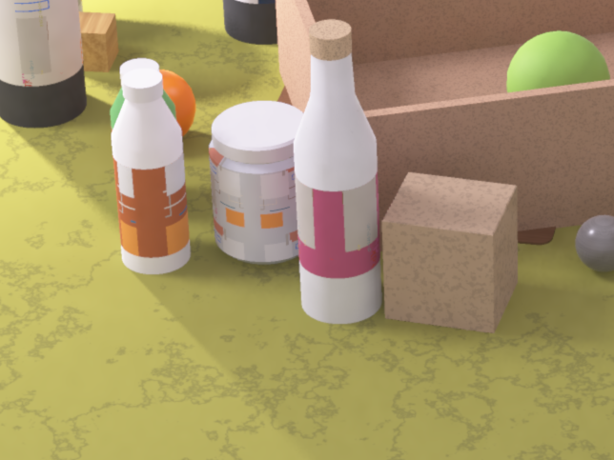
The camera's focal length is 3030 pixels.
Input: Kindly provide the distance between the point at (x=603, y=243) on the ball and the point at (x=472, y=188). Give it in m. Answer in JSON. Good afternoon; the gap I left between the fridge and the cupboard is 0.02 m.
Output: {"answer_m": 0.11}
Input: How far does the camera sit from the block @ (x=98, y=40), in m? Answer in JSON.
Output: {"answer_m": 2.57}
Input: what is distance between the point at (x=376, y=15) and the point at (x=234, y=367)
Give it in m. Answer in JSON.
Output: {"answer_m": 0.46}
